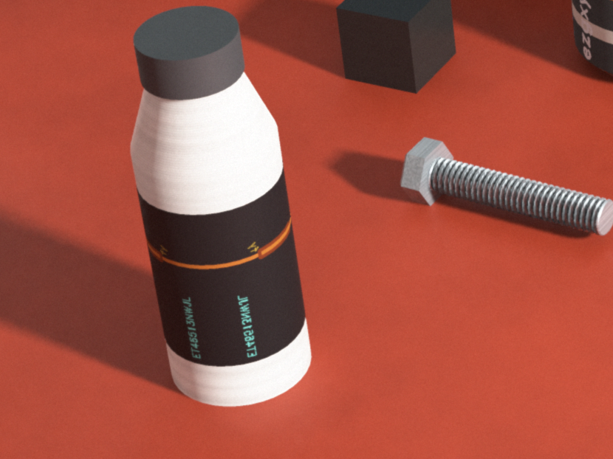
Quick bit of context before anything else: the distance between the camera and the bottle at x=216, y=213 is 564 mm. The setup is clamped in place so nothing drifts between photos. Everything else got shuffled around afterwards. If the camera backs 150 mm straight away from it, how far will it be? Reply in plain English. It works out to 714 mm.
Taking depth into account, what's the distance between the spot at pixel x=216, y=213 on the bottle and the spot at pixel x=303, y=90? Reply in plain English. Measured point to point, the spot at pixel x=216, y=213 on the bottle and the spot at pixel x=303, y=90 are 139 mm apart.
